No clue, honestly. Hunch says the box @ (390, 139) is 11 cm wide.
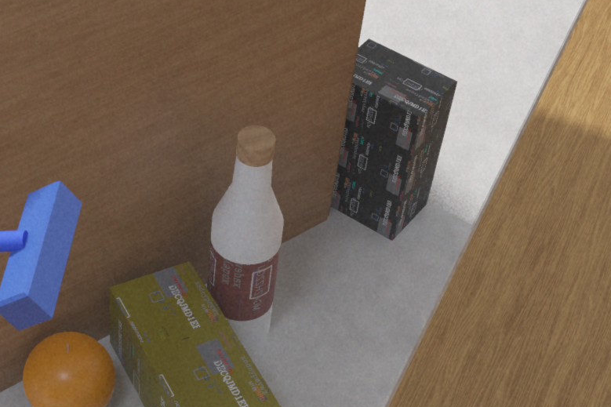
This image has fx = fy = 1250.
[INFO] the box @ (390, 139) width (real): 9.5 cm
